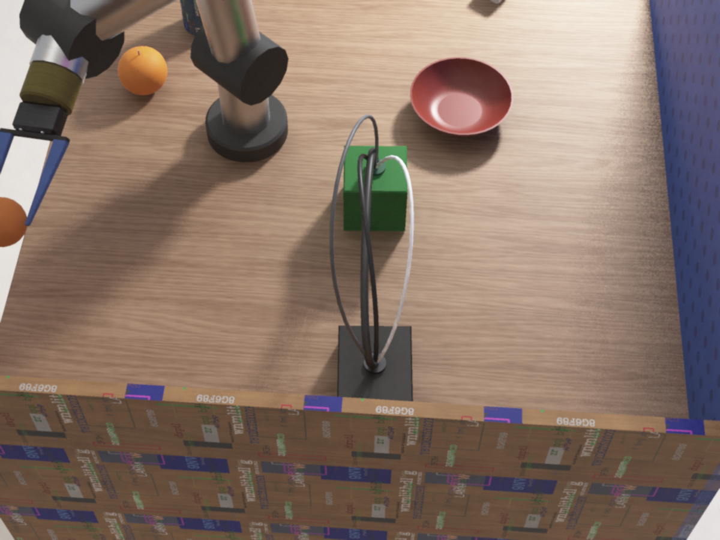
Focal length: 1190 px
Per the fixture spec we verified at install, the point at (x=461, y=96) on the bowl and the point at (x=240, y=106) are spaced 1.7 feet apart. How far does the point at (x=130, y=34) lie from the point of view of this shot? Depth: 9.1 feet.
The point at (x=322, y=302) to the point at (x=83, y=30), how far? I get 2.3 feet.
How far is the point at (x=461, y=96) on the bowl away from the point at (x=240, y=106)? I'll go with the given 1.7 feet.
